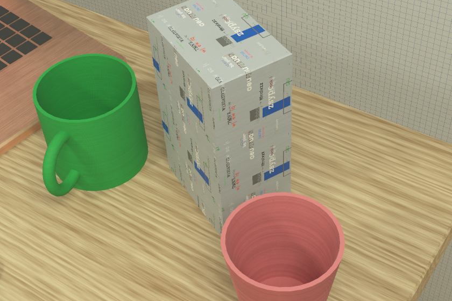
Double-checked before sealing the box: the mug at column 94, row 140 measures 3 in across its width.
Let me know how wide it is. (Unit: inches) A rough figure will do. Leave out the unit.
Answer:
3
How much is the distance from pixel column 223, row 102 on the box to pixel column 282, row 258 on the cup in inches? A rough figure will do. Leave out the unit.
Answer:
5
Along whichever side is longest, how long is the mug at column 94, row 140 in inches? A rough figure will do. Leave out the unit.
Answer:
4
